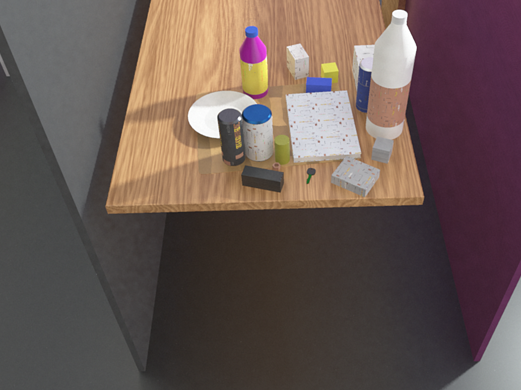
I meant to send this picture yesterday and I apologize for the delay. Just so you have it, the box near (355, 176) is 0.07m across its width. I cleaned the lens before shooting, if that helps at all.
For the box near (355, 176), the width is 0.07m.
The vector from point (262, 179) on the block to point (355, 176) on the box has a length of 0.16m.
